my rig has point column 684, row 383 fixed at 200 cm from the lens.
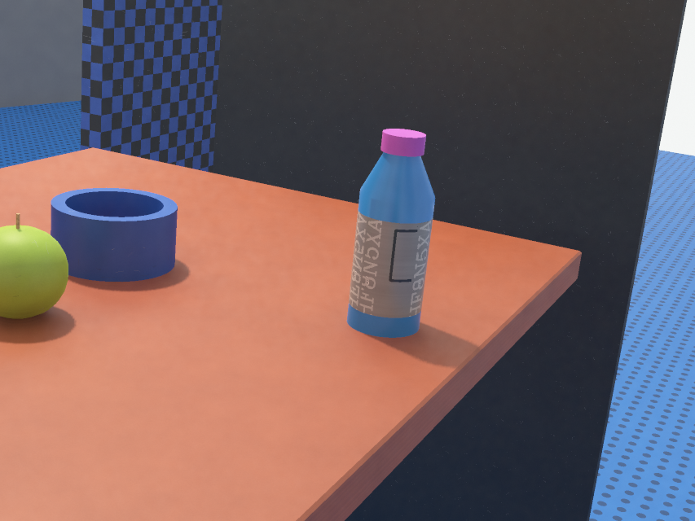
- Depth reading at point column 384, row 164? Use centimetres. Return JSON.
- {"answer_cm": 61.1}
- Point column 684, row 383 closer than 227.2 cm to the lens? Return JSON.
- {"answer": true}
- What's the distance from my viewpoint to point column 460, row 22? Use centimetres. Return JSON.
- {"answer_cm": 109.4}
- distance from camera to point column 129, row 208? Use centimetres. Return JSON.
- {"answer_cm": 73.6}
